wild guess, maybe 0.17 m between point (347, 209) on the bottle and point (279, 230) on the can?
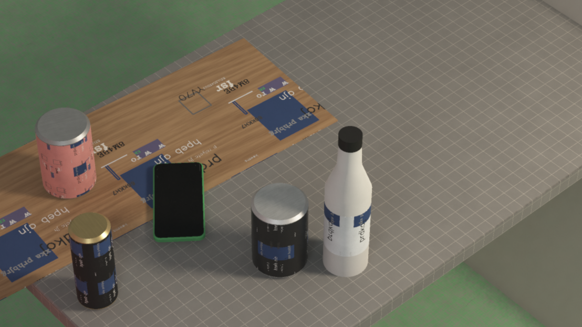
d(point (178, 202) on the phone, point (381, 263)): 0.29 m.
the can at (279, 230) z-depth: 2.04 m.
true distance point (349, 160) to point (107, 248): 0.32 m.
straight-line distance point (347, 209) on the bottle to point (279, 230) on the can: 0.09 m.
